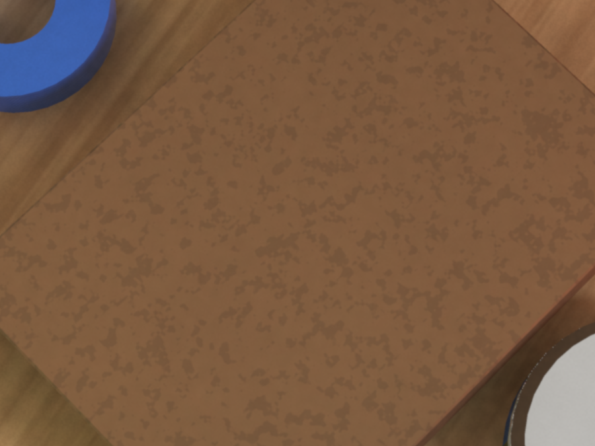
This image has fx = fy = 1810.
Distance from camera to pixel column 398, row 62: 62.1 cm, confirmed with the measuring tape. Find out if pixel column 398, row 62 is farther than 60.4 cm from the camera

yes

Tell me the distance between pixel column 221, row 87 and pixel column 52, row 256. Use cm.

8.2 cm

